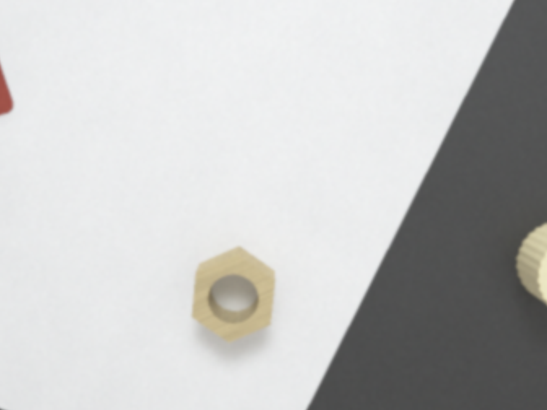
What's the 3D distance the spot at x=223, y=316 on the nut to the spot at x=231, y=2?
approx 10 centimeters

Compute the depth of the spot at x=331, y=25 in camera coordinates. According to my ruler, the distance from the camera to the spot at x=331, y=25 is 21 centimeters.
No need to estimate: it's 21 centimeters.

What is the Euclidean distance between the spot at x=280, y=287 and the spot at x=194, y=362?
4 centimeters

